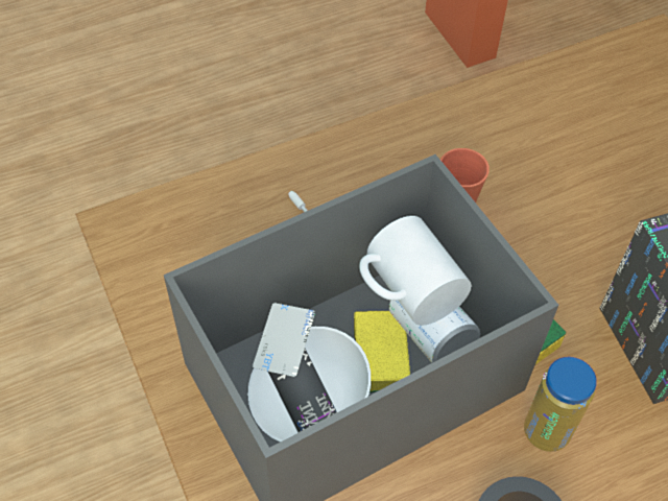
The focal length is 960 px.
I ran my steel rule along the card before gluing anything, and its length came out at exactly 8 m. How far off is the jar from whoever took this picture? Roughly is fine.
The depth is 113 centimeters.
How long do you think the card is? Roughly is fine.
I think there's been a mix-up: it looks like 8 centimeters, not 8 m.
